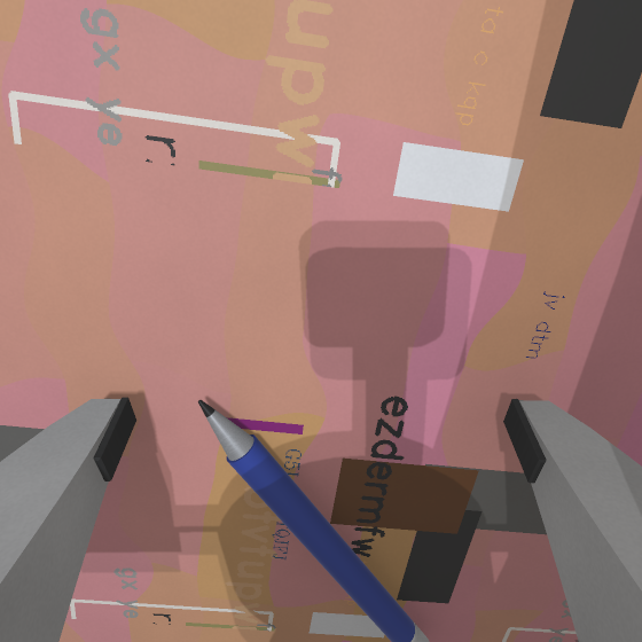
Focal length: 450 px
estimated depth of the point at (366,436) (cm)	13
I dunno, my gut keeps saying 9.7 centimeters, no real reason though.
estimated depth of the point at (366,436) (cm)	13
